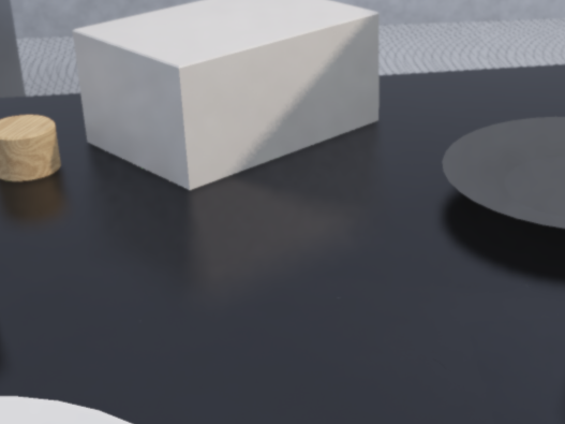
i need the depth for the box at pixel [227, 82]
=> I'd say 20.7 inches.
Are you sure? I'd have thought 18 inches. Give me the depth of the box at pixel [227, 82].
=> About 20.7 inches.
